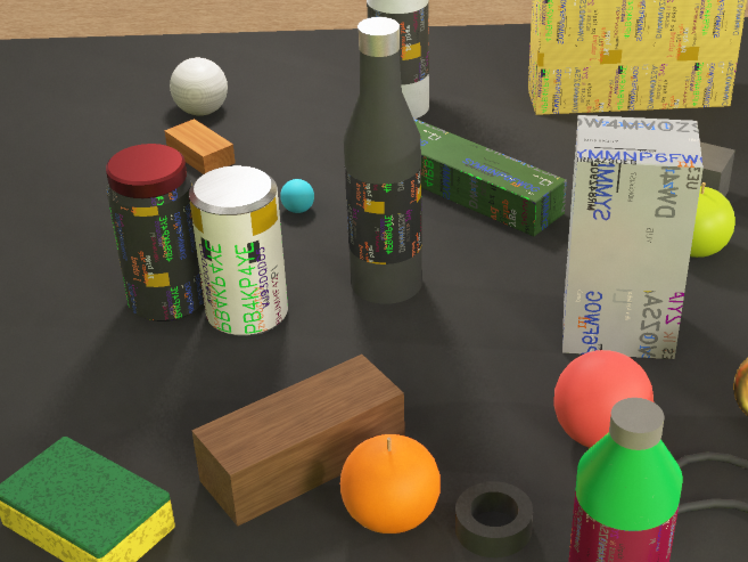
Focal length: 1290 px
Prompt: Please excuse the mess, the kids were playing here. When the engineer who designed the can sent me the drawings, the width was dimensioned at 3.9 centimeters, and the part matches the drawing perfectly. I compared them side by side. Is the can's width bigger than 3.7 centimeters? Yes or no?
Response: Yes

